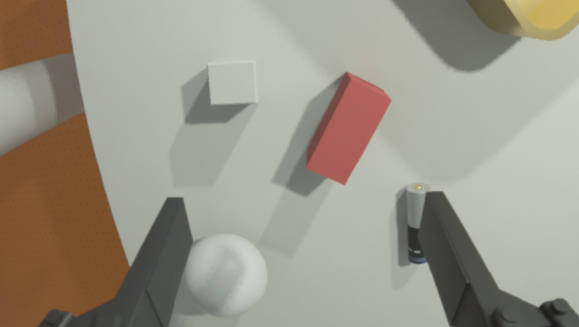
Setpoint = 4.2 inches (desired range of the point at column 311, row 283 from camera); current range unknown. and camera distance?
Around 13.1 inches
